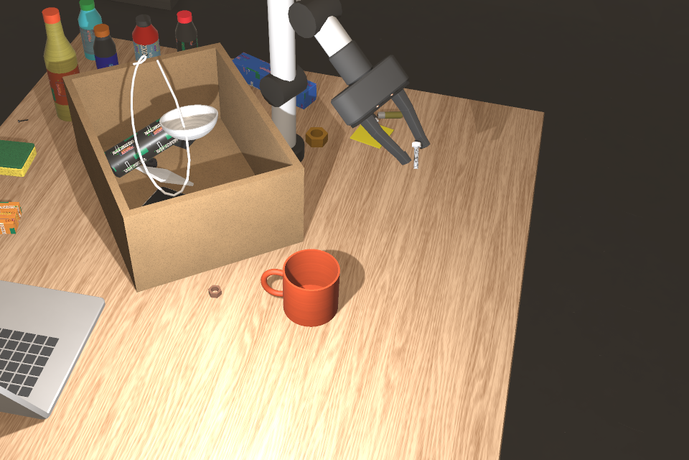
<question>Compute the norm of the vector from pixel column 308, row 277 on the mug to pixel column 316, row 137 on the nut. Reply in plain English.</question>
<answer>37 cm</answer>
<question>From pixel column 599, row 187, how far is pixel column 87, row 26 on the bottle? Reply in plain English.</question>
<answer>I'd say 161 cm.</answer>
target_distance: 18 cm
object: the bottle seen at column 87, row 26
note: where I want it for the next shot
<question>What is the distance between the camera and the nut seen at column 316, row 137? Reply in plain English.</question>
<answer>Somewhere near 175 cm.</answer>
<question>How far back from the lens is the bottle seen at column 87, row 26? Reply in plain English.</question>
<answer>Somewhere near 188 cm.</answer>
